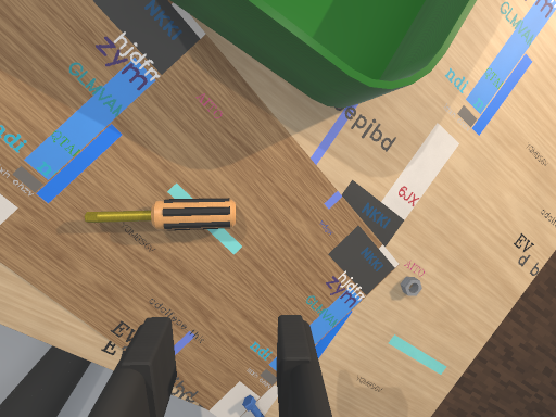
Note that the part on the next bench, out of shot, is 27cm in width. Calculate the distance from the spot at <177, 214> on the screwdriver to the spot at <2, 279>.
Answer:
16.9cm
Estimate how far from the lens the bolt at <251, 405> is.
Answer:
30.8cm
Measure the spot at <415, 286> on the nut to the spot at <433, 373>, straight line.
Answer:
13.4cm
